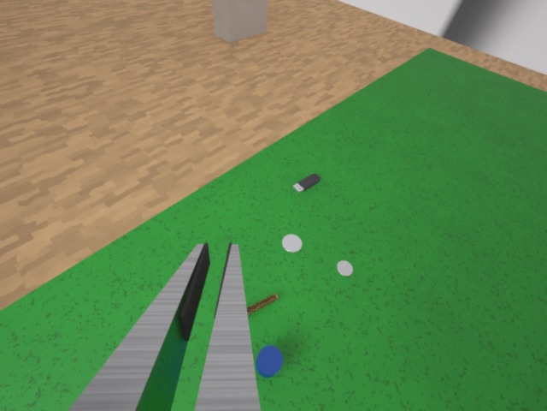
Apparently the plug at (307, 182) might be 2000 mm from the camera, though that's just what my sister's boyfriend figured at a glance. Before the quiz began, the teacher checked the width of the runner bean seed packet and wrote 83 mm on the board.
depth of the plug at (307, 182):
381 mm.
